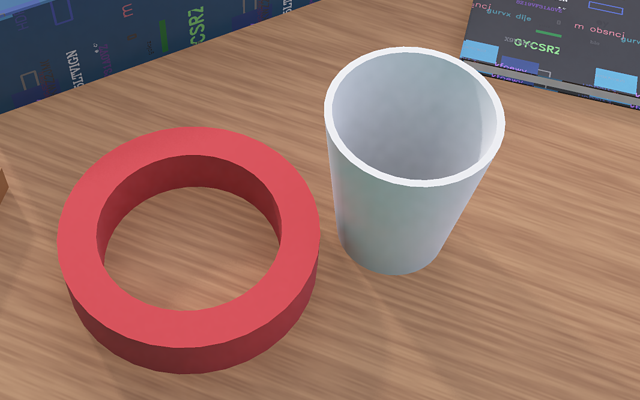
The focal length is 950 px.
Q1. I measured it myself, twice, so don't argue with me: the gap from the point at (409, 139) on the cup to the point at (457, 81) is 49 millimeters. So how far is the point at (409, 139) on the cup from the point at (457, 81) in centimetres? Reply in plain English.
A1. The straight-line distance between the point at (409, 139) on the cup and the point at (457, 81) is 4.9 centimeters.

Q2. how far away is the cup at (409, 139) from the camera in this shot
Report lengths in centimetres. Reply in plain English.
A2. The distance from the camera to the cup at (409, 139) is 48.3 centimeters.

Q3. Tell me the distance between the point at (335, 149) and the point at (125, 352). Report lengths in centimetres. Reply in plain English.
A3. The vector from the point at (335, 149) to the point at (125, 352) has a length of 13.7 centimeters.

